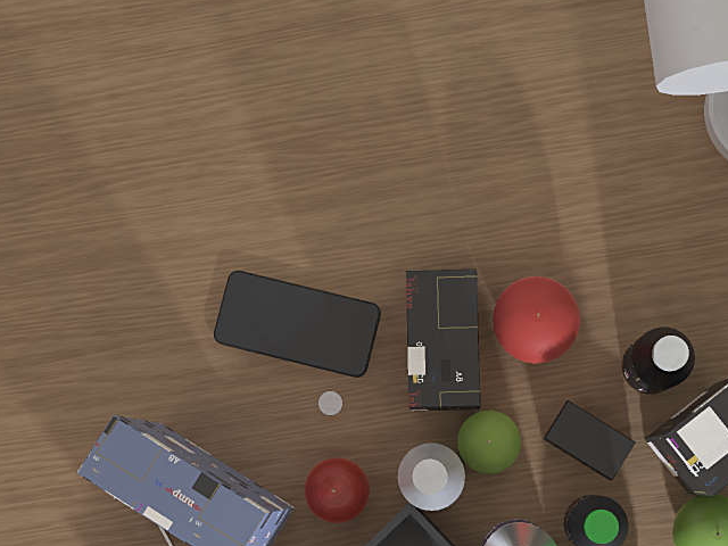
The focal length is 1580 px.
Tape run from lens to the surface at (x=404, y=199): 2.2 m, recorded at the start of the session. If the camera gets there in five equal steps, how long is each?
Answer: 0.44 m.
